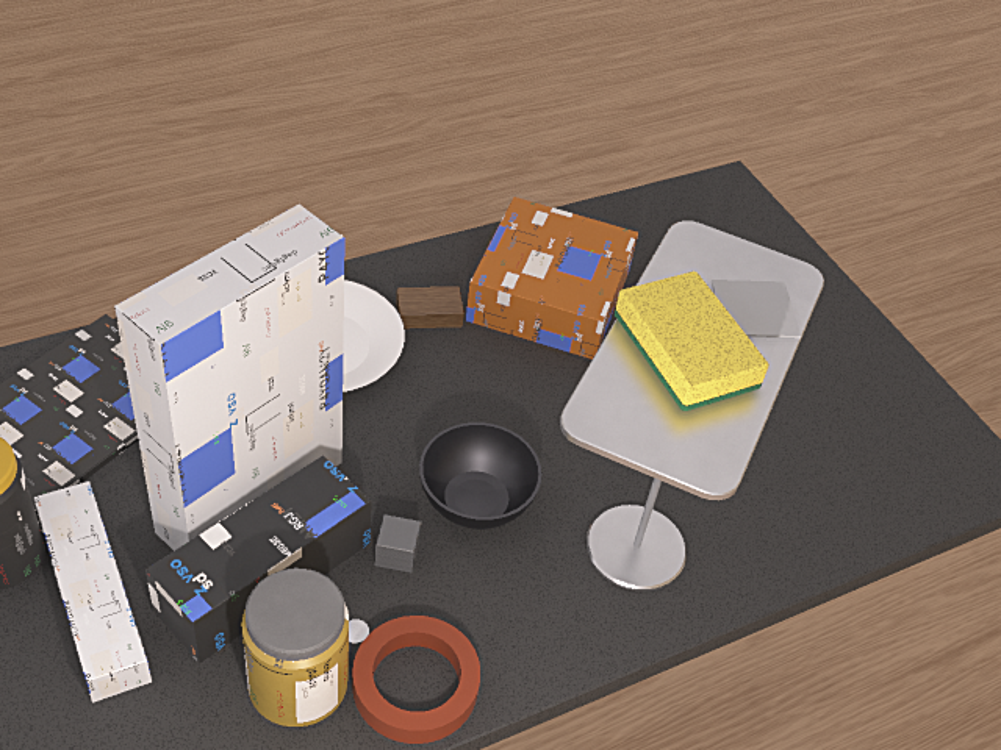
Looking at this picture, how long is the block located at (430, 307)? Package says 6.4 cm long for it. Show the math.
Real span ≈ 6.4 cm (as stated)
So the length is 6.4 cm.
